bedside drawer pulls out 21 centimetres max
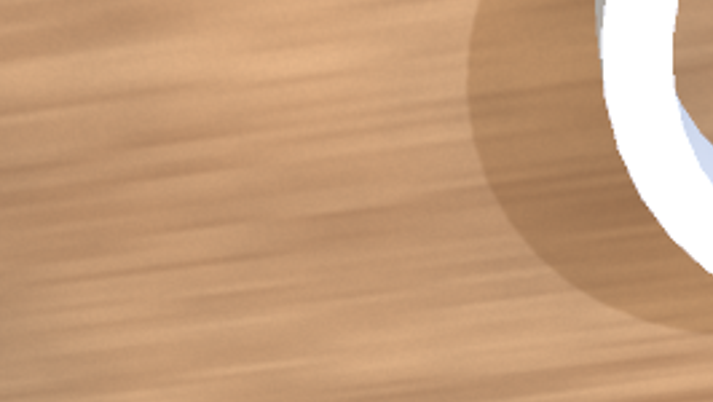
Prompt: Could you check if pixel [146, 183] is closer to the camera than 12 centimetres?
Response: nope

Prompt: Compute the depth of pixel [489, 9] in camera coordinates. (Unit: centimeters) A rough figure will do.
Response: 16

